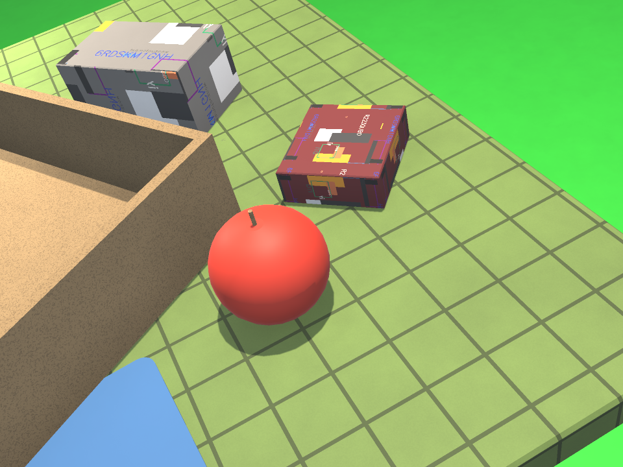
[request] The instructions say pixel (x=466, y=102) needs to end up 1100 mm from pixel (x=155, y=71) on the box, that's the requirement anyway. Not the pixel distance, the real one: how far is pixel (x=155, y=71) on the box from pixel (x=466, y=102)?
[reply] around 1214 mm
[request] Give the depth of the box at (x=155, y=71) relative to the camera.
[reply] around 529 mm
